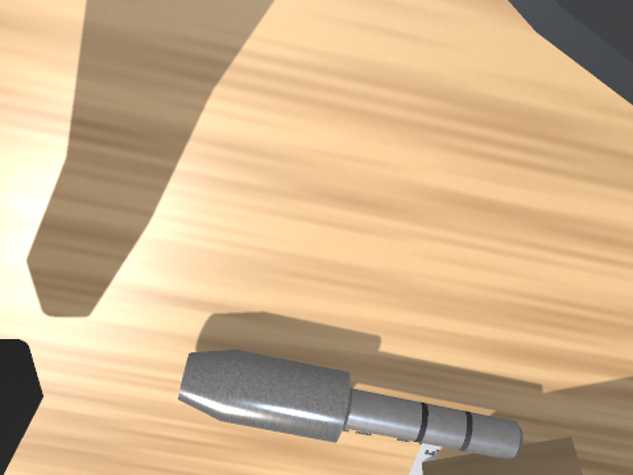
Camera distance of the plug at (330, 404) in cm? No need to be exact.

About 11 cm.

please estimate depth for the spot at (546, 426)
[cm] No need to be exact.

Estimated at 13 cm.

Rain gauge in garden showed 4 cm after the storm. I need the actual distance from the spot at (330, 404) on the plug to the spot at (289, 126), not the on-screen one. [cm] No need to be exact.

About 4 cm.

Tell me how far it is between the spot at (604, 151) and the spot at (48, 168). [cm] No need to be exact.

8 cm or so.

